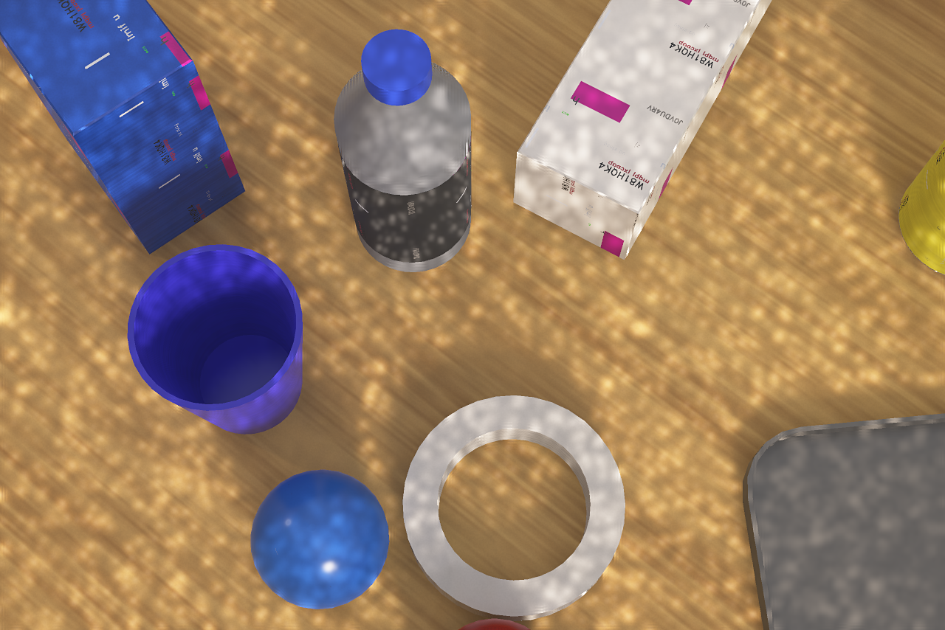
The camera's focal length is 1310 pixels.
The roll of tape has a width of 11 cm.
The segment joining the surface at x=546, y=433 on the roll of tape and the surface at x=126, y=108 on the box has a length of 26 cm.
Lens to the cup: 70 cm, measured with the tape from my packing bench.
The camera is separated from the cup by 70 cm.
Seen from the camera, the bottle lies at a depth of 60 cm.
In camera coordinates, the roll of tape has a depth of 67 cm.
